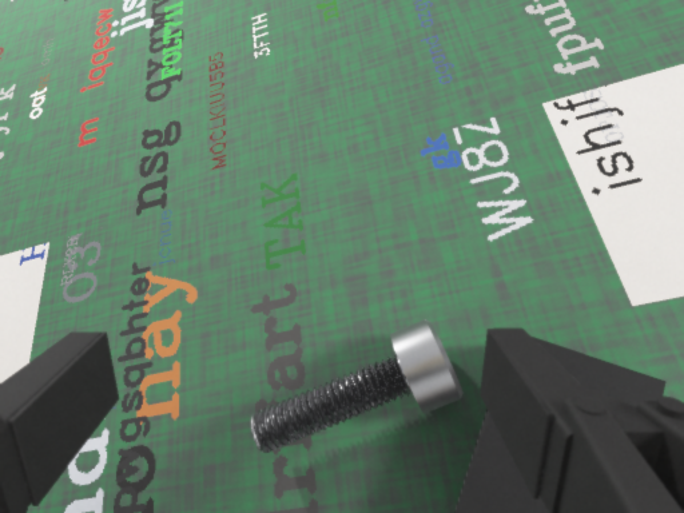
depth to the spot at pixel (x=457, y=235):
191 mm
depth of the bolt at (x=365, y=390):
156 mm
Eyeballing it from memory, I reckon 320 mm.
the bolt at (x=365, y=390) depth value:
156 mm
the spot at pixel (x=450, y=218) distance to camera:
195 mm
